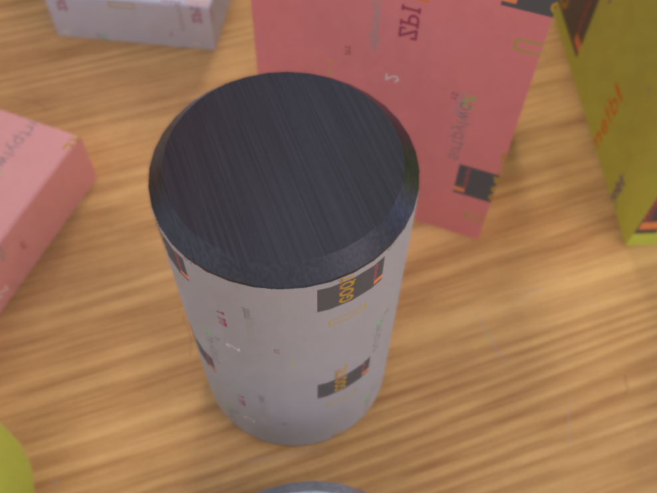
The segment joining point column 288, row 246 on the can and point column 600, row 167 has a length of 0.22 m.
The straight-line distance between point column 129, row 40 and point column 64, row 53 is 0.03 m.
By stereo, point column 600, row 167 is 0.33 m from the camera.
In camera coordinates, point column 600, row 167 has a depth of 0.33 m.
